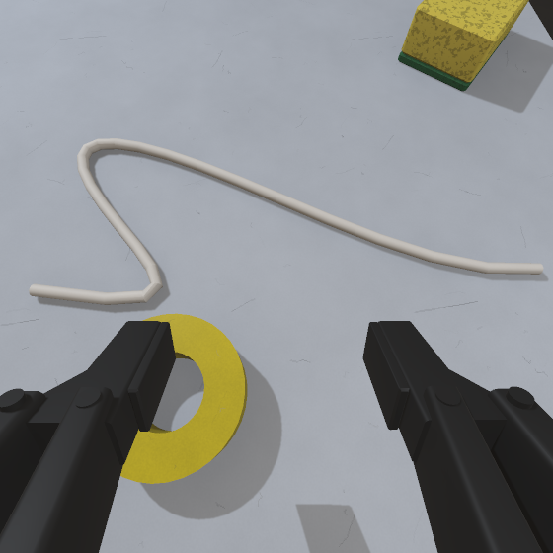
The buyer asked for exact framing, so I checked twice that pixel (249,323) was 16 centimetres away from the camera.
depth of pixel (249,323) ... 16 centimetres
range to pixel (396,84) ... 23.3 centimetres
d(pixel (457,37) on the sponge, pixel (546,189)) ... 11.4 centimetres
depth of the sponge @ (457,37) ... 20.9 centimetres
